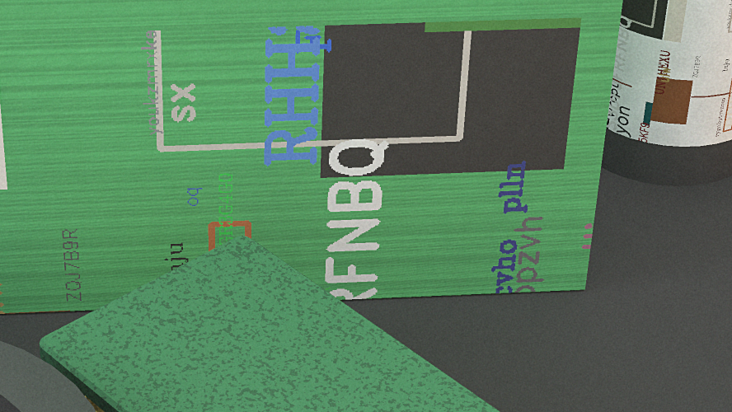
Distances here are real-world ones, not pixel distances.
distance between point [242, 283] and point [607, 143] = 157 mm
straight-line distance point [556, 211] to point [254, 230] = 85 mm
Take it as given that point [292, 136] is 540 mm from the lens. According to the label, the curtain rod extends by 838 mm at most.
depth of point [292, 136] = 540 mm
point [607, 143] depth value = 631 mm
